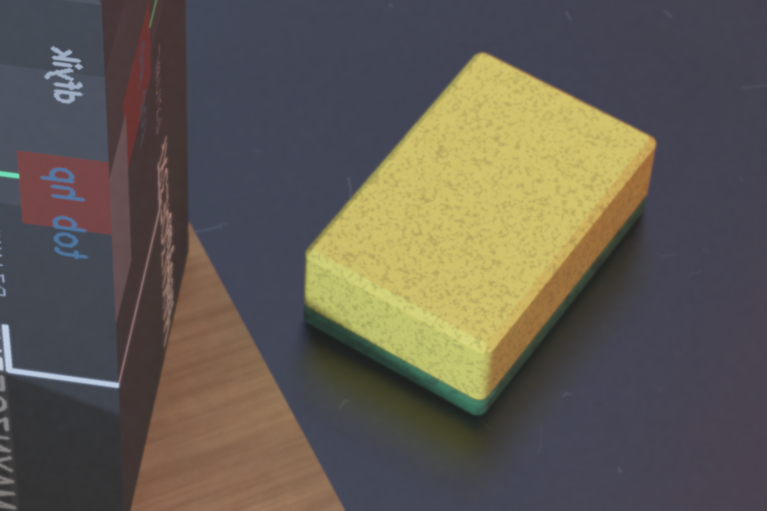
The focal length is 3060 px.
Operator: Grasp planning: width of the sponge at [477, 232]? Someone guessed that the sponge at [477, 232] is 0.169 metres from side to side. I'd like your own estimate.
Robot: 0.062 metres.
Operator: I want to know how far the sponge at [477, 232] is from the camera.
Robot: 0.795 metres.
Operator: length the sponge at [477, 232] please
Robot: 0.091 metres.
